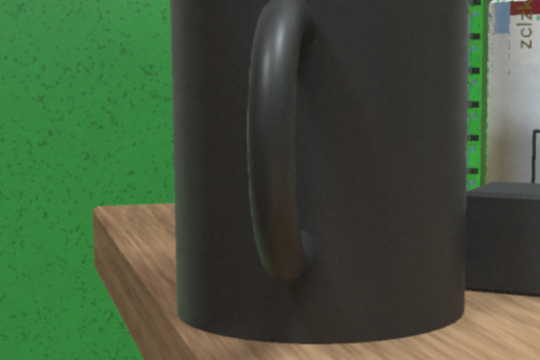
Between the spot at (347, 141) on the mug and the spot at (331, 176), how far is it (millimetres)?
roughly 9 millimeters
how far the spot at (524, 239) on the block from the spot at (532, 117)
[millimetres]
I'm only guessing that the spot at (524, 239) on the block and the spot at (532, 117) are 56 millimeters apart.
roughly 59 millimeters
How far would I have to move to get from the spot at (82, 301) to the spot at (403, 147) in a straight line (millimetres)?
roughly 1661 millimeters
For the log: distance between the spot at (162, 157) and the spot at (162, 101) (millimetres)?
roughly 92 millimeters
